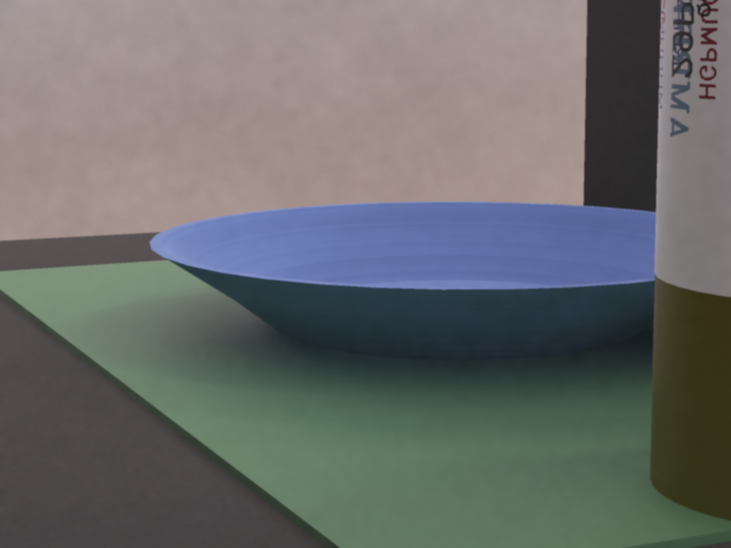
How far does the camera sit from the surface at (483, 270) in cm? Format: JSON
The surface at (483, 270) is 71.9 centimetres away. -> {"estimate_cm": 71.9}
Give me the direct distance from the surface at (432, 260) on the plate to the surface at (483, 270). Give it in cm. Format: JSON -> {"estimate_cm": 2.3}
